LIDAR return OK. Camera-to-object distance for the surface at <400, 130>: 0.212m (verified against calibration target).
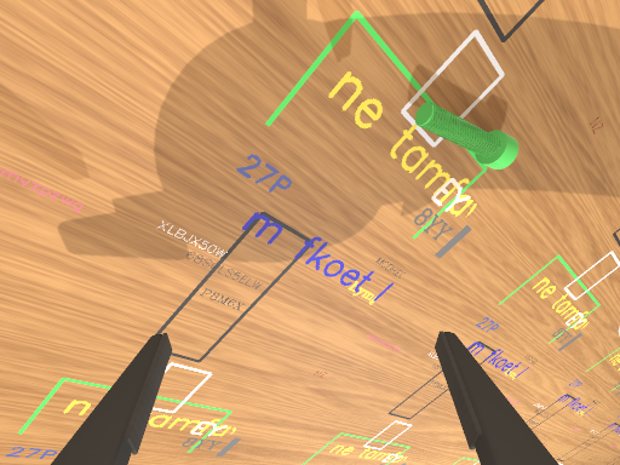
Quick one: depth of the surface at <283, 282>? 0.254m
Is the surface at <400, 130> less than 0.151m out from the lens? No
